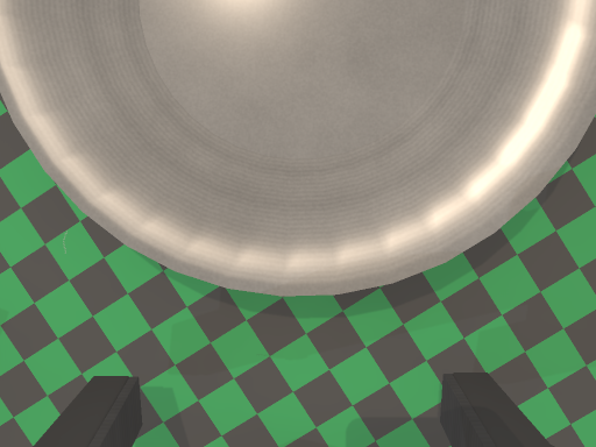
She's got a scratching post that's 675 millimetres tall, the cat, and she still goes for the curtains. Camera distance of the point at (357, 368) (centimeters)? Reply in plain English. 14.1 centimetres from the camera.
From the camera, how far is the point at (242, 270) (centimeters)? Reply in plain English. Looks like 12.1 centimetres.
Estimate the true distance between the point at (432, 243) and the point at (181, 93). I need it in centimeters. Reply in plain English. I get 7.3 centimetres.
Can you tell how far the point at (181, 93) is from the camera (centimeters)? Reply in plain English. Somewhere near 13.3 centimetres.
